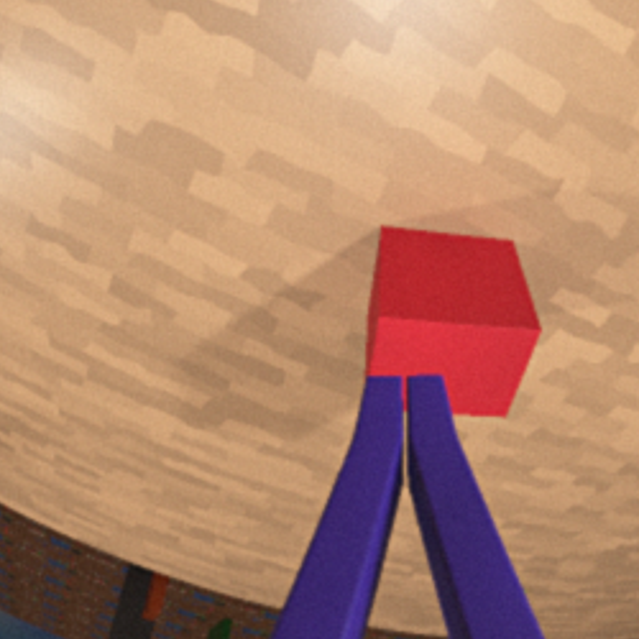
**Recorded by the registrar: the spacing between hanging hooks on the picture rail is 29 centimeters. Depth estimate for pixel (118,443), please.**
34.4 centimeters

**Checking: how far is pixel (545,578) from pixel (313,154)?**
41.6 centimeters

